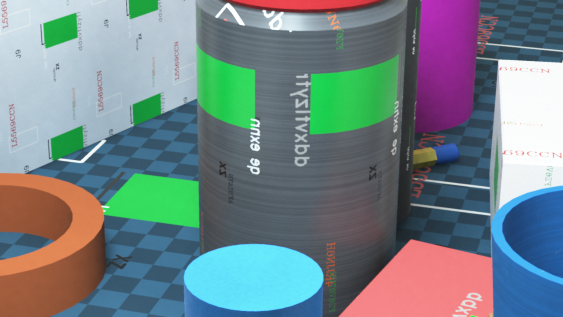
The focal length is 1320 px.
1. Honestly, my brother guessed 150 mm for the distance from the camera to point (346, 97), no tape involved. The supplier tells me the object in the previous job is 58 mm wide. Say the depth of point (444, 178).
678 mm
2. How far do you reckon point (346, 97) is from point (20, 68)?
228 mm
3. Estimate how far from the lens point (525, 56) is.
855 mm
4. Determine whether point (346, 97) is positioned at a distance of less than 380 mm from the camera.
No
